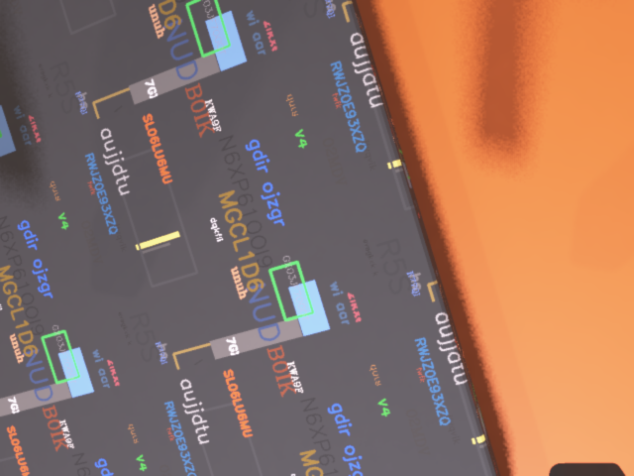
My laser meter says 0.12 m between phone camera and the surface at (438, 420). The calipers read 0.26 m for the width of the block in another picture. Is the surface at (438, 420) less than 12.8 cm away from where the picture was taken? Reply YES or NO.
YES

